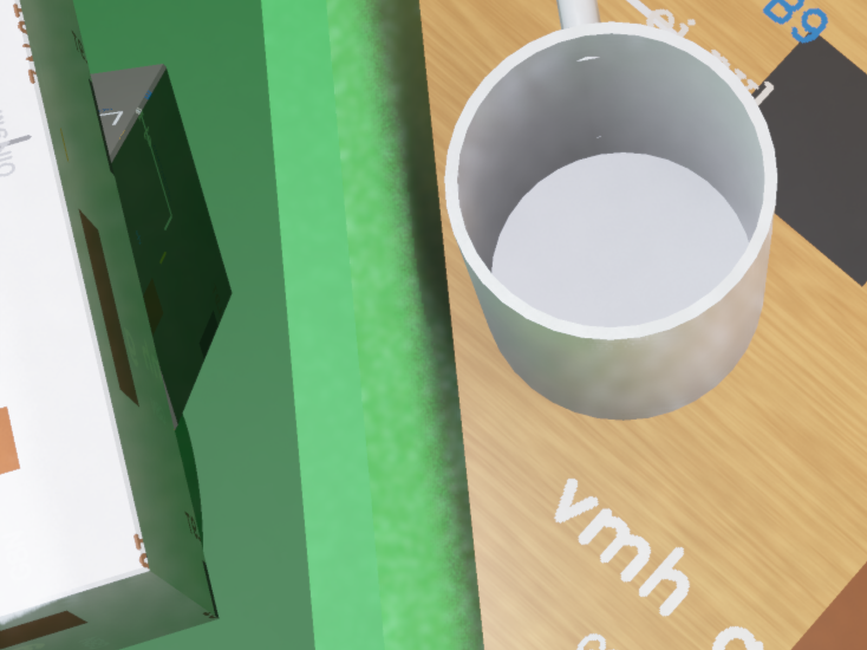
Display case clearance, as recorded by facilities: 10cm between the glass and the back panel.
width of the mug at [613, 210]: 9.1cm.
